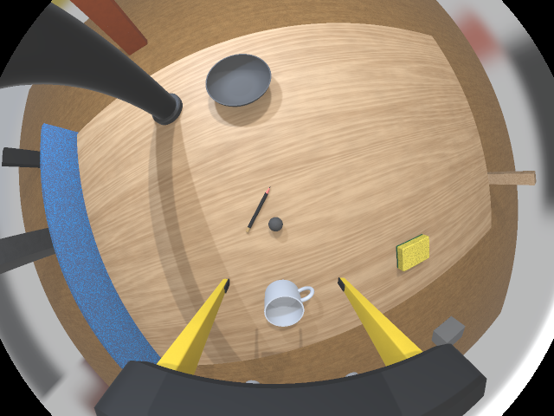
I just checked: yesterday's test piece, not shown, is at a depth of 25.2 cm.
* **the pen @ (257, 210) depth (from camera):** 43.6 cm
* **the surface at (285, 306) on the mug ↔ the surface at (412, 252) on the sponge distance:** 39 cm
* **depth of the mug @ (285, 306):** 46.6 cm
